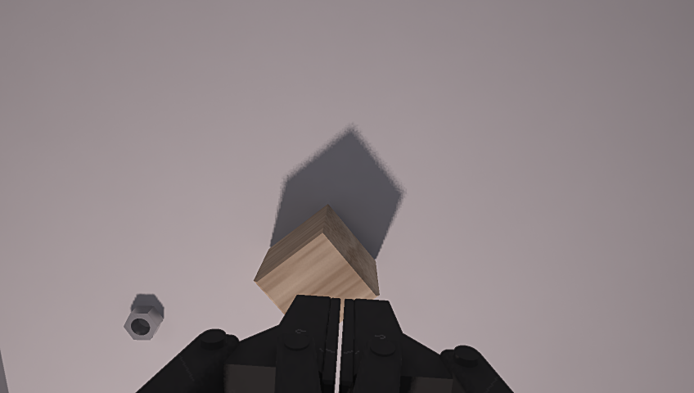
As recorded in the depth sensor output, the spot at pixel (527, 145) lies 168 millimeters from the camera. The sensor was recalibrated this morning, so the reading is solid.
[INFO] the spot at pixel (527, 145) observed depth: 168 millimeters.
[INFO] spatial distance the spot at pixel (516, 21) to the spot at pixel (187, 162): 129 millimeters.
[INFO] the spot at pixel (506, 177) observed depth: 171 millimeters.
